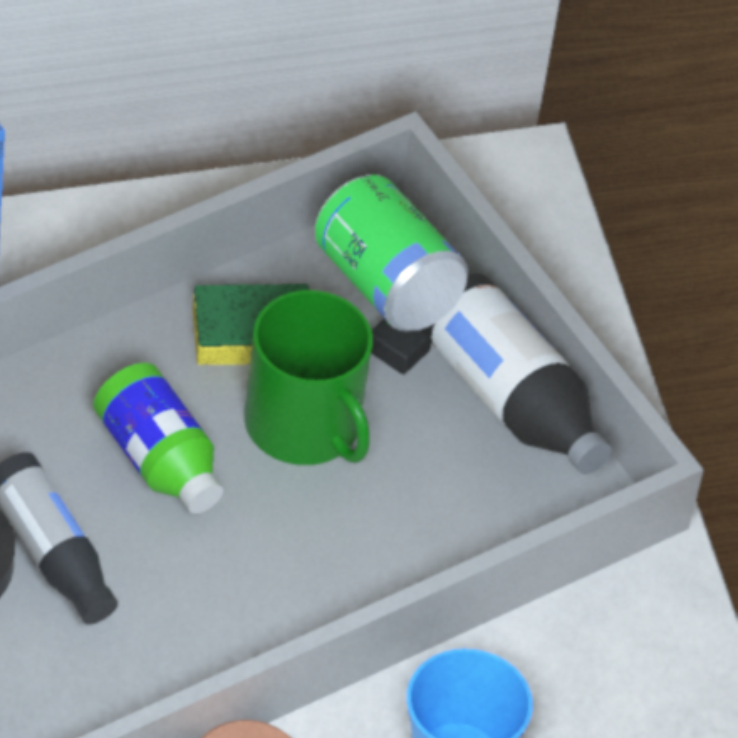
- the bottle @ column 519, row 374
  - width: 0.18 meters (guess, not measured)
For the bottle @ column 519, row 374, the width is 0.07 meters.
